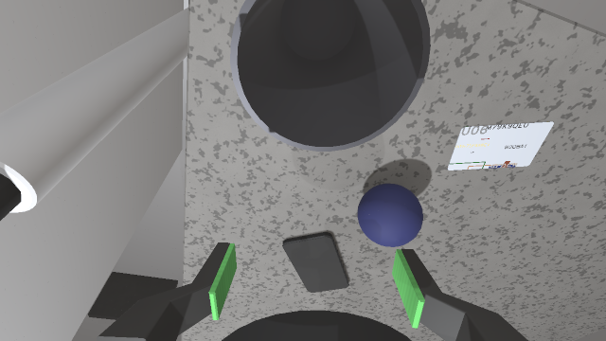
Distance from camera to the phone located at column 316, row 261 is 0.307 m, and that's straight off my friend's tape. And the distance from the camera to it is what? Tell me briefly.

0.307 m.

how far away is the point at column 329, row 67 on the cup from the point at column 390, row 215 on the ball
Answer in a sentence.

I get 0.114 m.

